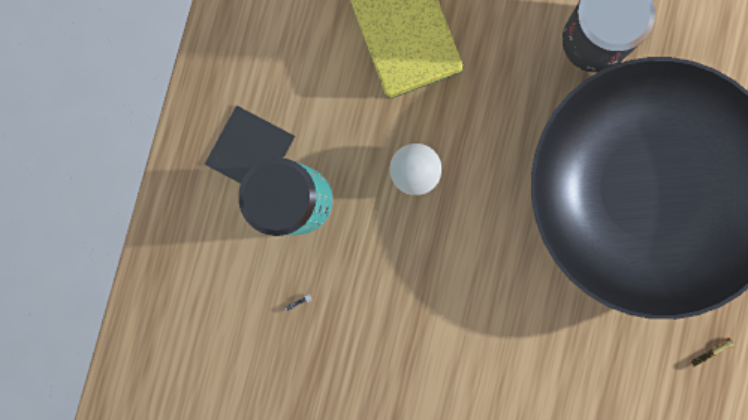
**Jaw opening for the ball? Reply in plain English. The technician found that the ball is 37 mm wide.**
37 mm

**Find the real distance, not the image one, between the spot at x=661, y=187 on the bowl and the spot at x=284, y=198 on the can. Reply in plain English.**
I get 304 mm.

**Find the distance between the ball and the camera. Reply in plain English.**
That's 947 mm.

